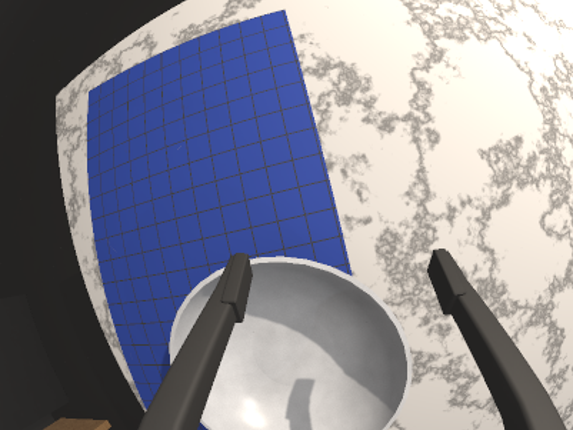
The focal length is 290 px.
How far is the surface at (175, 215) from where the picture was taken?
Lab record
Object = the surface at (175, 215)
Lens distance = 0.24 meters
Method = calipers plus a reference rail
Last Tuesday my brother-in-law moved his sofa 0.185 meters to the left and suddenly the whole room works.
0.24 meters
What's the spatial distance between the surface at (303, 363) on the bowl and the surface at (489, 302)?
About 0.165 meters
